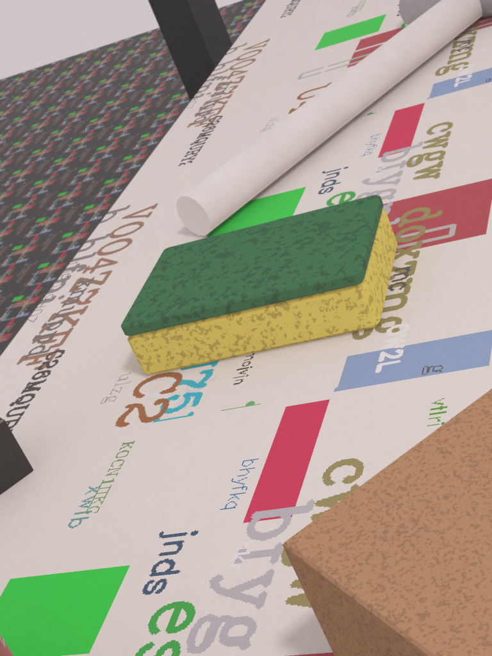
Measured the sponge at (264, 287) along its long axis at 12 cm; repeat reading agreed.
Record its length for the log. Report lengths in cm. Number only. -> 12
